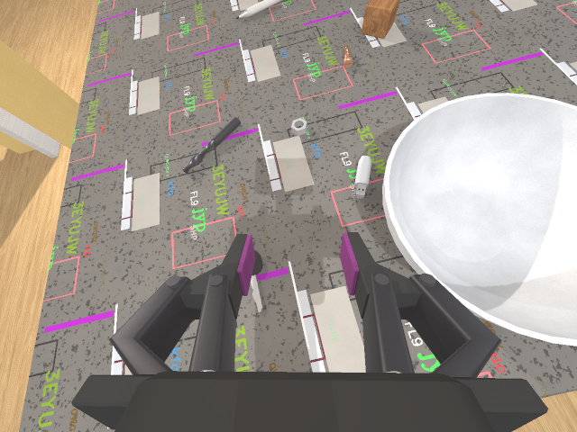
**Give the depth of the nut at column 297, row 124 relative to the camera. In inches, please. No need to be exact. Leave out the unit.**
10

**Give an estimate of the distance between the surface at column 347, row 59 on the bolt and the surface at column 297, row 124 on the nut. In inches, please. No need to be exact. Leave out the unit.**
4

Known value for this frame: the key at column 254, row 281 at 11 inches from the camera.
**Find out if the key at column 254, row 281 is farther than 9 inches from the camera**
yes

